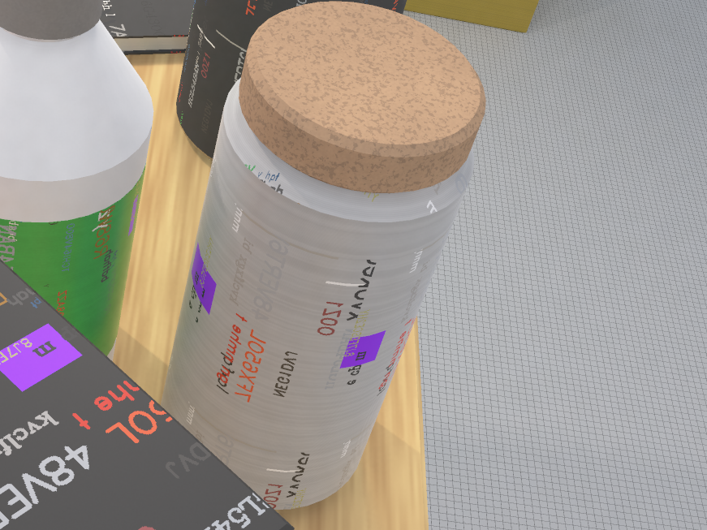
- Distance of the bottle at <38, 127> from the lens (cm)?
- 32.9 centimeters.
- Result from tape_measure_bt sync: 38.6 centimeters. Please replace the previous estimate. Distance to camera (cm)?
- 38.6 centimeters.
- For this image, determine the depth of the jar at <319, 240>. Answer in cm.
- 37.3 centimeters.
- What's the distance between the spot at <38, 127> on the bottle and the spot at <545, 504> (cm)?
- 161.8 centimeters.
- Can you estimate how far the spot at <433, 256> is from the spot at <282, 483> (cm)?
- 10.4 centimeters.
